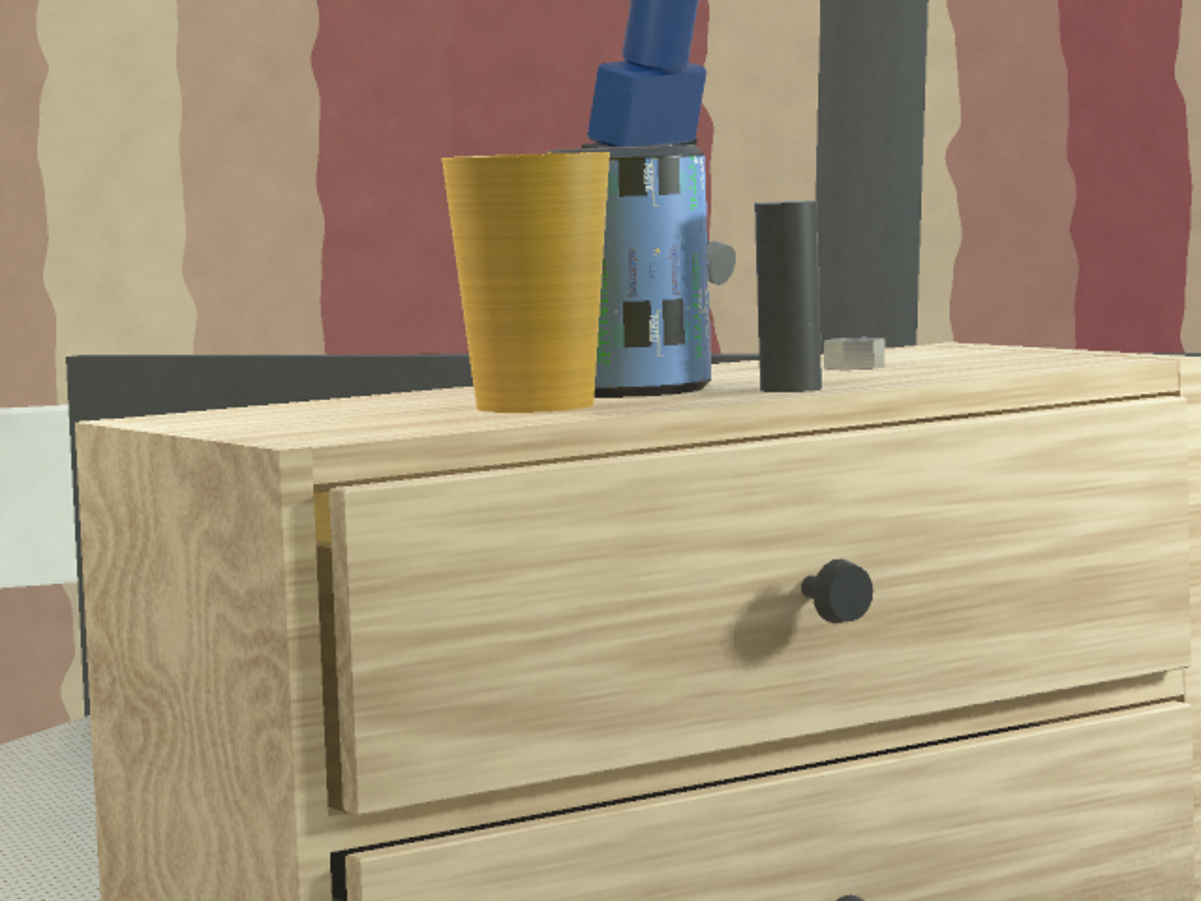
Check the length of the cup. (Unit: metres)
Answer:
0.11
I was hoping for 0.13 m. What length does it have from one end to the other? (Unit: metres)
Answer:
0.11
